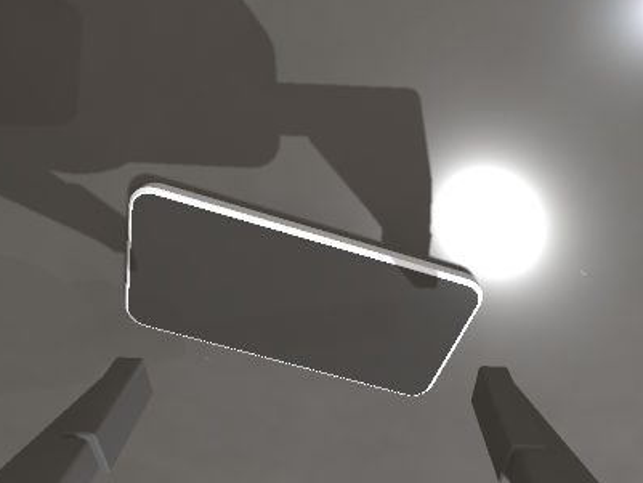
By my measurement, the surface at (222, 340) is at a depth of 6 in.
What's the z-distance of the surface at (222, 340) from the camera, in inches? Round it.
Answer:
6 in
